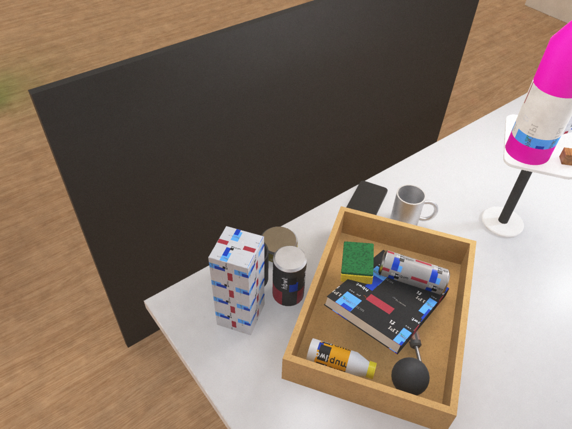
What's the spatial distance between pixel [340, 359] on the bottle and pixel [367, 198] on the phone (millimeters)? 473
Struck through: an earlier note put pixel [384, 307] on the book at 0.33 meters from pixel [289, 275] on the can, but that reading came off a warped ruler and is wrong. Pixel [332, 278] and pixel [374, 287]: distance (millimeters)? 117
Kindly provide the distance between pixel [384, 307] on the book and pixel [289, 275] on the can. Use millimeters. 191
